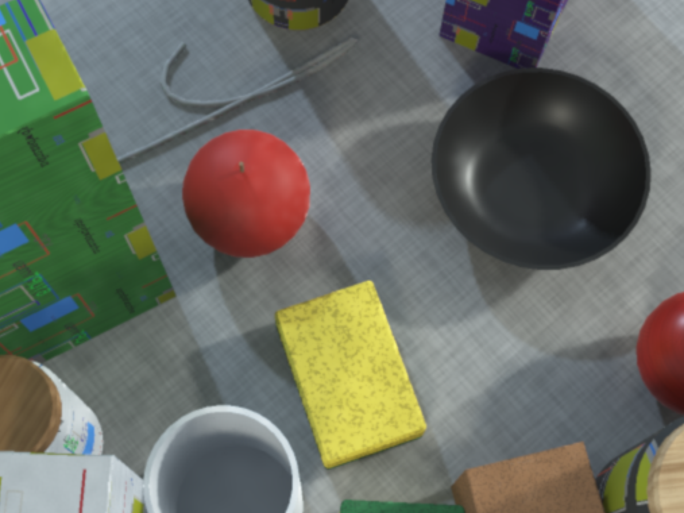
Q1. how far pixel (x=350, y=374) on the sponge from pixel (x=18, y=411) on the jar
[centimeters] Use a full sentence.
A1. The segment joining pixel (x=350, y=374) on the sponge and pixel (x=18, y=411) on the jar has a length of 19.6 centimetres.

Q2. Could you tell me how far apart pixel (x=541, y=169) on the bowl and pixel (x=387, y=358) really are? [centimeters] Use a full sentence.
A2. The segment joining pixel (x=541, y=169) on the bowl and pixel (x=387, y=358) has a length of 16.9 centimetres.

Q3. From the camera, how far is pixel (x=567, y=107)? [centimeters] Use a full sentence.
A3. Along the camera's viewing axis, pixel (x=567, y=107) is 72.8 centimetres out.

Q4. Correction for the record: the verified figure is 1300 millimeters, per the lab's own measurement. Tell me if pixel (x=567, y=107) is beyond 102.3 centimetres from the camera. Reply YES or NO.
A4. YES

